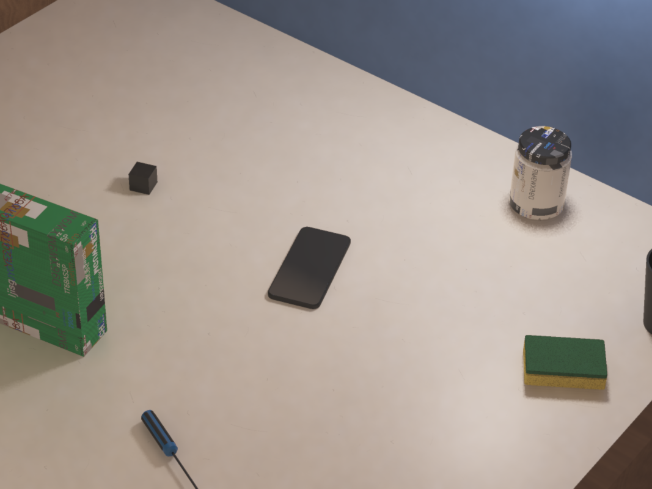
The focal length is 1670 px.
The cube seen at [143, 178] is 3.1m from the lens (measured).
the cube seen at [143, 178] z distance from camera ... 3.1m
